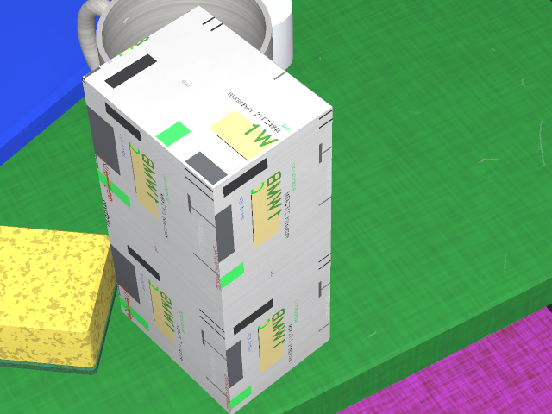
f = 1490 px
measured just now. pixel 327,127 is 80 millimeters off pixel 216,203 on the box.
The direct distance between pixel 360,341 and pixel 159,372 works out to 132 millimeters.
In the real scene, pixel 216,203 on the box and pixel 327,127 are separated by 80 millimeters, point to point.
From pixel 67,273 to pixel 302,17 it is 331 millimeters.
